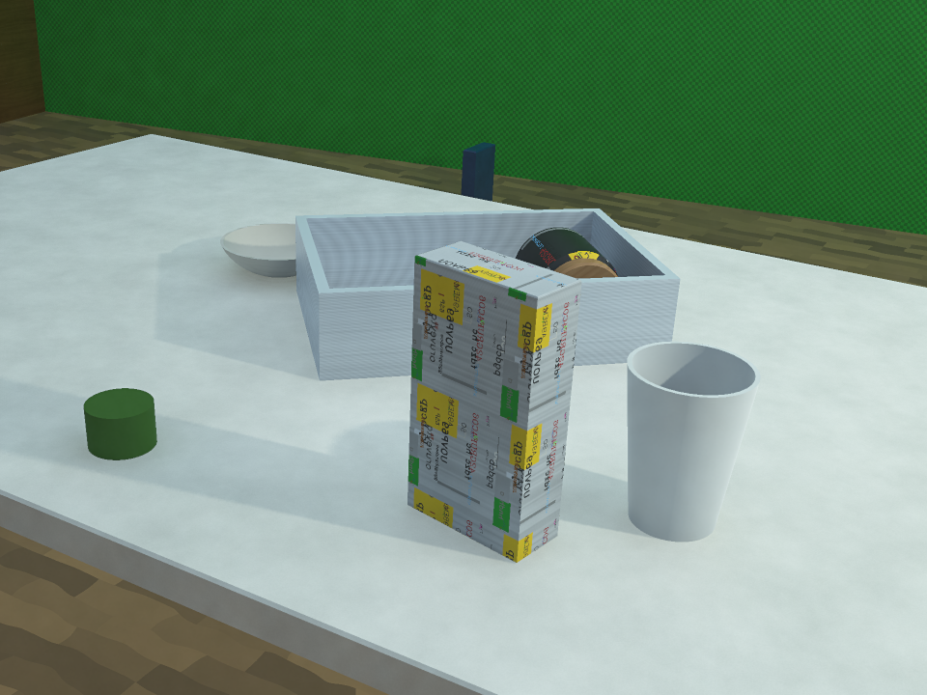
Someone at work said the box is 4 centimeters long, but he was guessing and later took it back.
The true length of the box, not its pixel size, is 18 centimeters.
